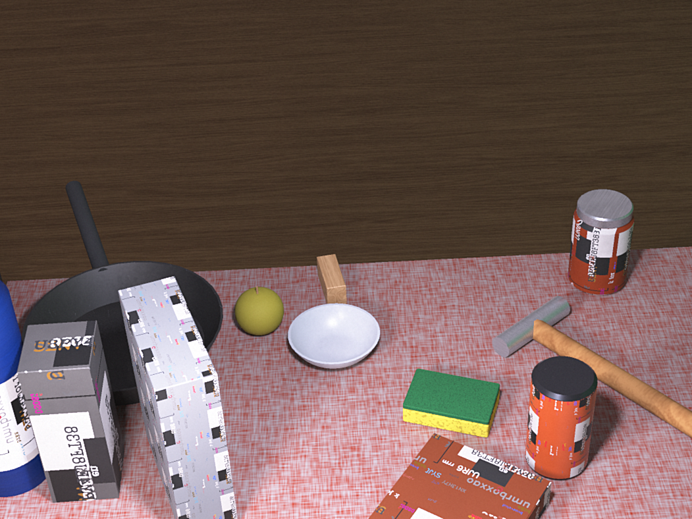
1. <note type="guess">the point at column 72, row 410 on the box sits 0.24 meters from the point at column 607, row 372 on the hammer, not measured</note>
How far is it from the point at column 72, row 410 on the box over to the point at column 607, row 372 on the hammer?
About 0.594 meters apart.
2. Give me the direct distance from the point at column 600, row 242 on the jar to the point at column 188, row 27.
Close to 2.666 meters.
